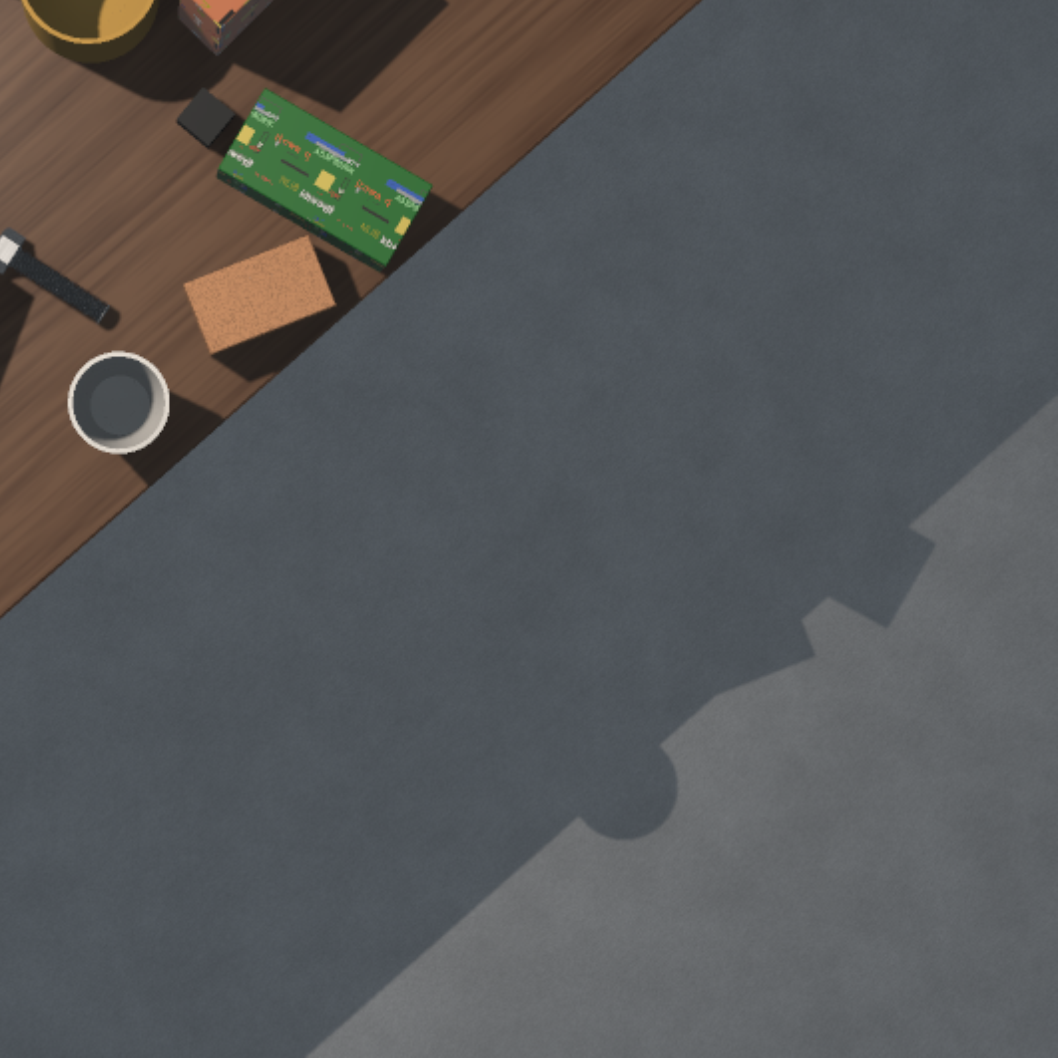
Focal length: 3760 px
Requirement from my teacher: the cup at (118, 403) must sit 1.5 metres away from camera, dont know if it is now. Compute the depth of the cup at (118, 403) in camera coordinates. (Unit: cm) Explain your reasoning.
Actual size ≈ 6.6 cm
Edge pixels: (68, 403), (168, 403)
Size in pixels = 168 - 68 = 100 px
Distance = focal length × actual size / size in pixels = 3760 × 6.6 / 100 = 248.2 cm
